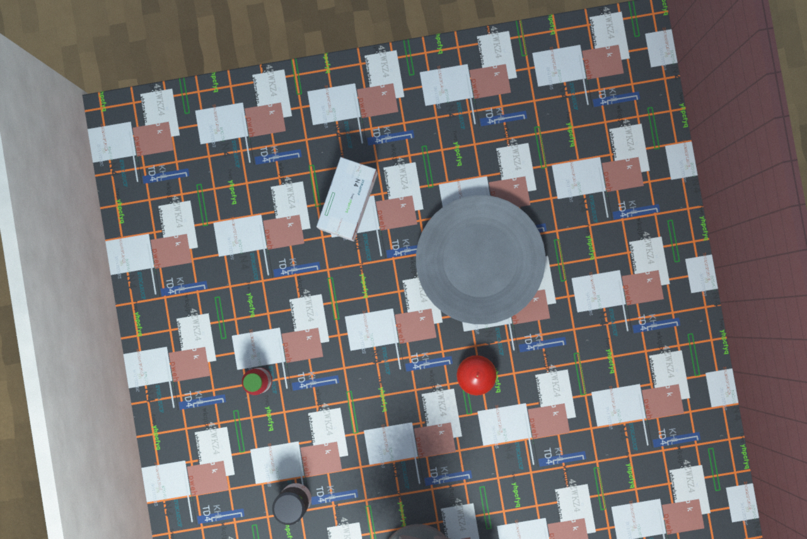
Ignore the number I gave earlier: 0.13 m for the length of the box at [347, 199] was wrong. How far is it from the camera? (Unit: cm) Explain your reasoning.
True size ≈ 12.5 cm
Opposite edges: (335, 234), (359, 164)
Apparent size = √((359 − 335)² + (234 − 164)²) = 74 px
Focal length ≈ 1360 px
Distance = focal length × true size ÷ apparent size = 1360 × 12.5 ÷ 74 = 229.7 cm
